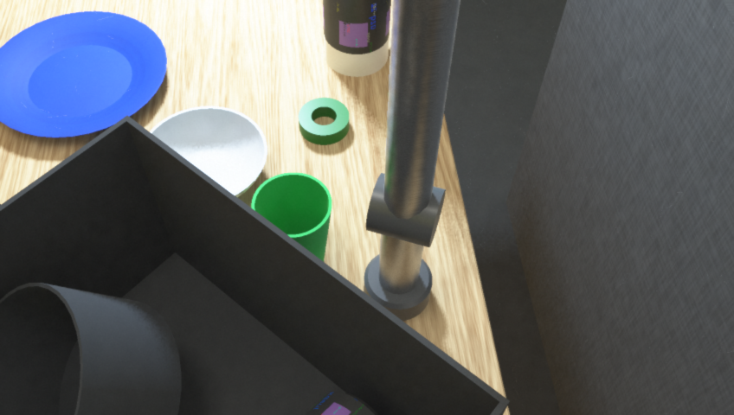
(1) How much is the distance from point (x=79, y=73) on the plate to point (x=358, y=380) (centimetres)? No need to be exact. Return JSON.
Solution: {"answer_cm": 59}
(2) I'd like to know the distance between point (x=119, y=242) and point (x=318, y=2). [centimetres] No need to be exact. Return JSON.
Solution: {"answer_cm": 51}
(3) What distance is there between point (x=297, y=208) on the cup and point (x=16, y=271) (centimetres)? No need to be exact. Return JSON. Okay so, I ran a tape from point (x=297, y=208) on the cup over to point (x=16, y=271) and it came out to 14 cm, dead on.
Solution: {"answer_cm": 14}
